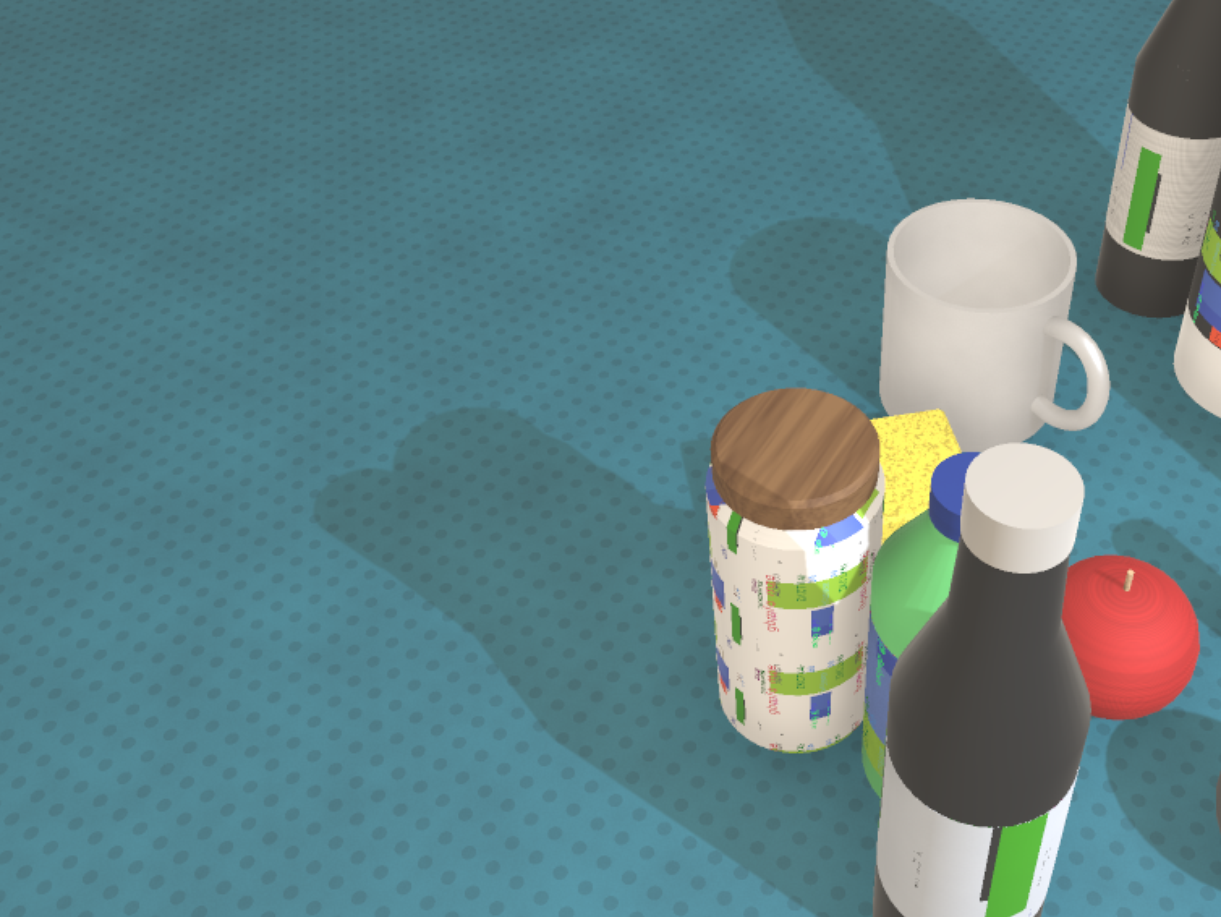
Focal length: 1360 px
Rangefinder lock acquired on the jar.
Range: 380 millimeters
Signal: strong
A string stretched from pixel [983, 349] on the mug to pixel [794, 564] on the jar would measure 165 millimeters.
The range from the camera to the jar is 380 millimeters.
